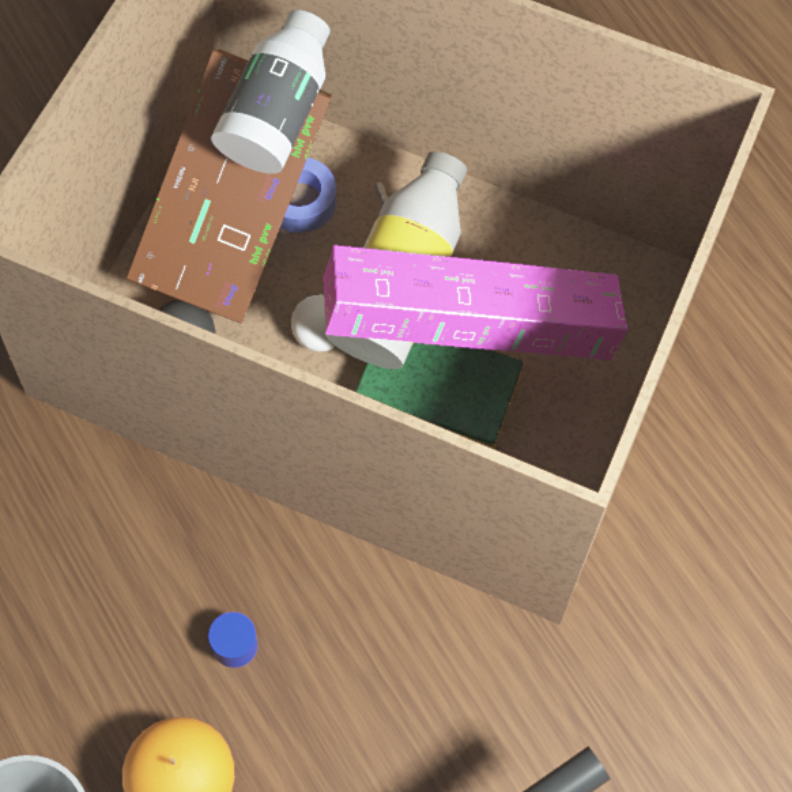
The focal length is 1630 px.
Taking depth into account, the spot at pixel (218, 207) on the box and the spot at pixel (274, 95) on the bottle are 0.106 meters apart.
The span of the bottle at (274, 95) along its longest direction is 0.109 meters.
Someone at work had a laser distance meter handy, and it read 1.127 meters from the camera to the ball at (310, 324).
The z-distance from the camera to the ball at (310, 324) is 1.127 meters.
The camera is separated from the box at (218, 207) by 1.111 meters.
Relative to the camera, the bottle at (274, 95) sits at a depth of 1.042 meters.
